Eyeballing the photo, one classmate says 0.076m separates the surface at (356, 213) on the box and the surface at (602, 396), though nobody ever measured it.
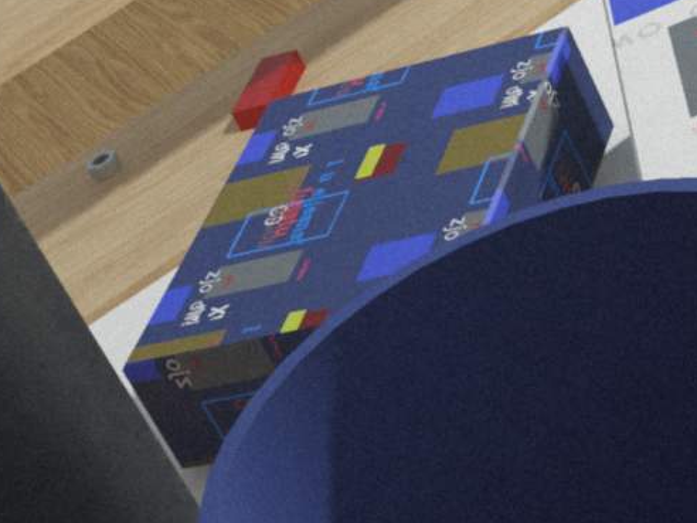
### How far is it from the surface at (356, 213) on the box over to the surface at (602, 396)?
0.126m

